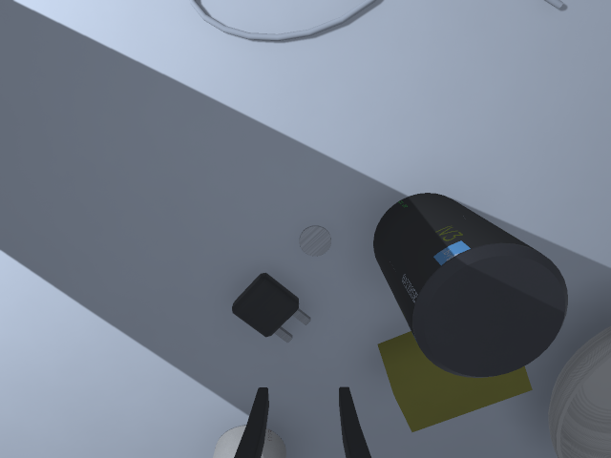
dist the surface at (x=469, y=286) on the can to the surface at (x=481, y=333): 0.027 metres
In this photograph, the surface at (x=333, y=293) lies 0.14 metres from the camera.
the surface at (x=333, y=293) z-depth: 0.14 metres
